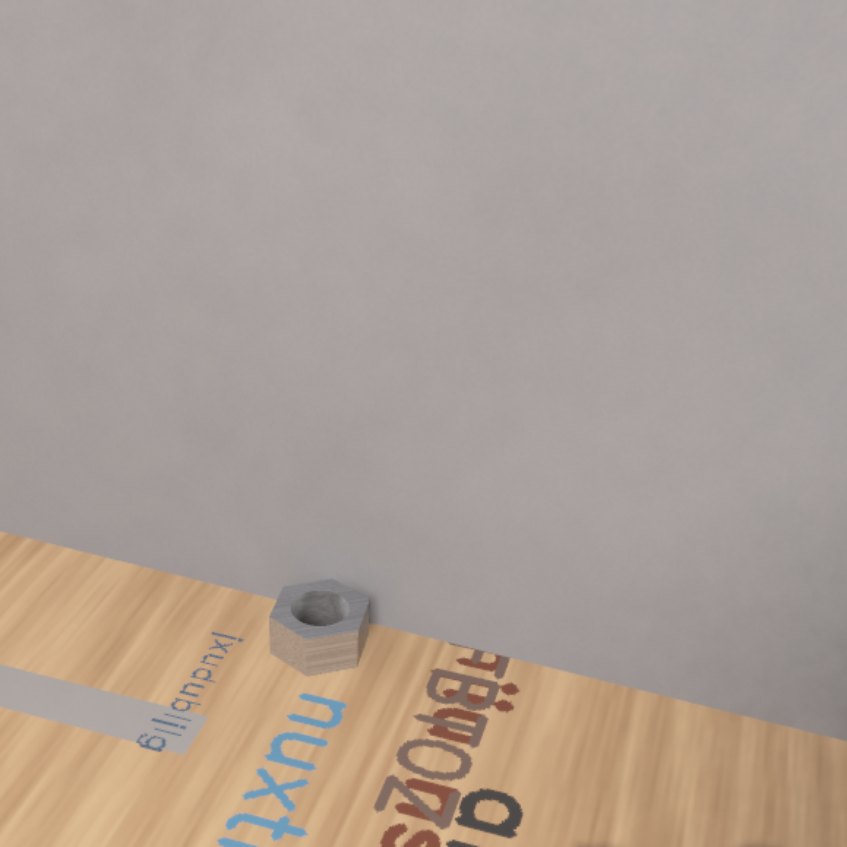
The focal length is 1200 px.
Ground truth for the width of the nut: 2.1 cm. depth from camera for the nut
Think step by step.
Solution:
Real size: about 2.1 cm (given)
Opposite edges: (269, 627), (367, 627)
Size in pixels = 367 - 269 = 98 px
Distance = focal length * real size / size in pixels = 1200 * 2.1 / 98 = 25.7 cm
